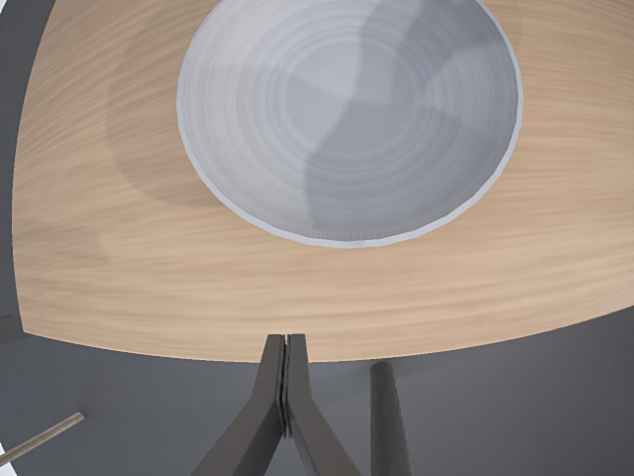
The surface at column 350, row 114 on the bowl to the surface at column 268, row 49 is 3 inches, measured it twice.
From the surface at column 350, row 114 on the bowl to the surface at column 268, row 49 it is 3 inches.
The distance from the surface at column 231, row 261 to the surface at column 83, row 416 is 90 inches.
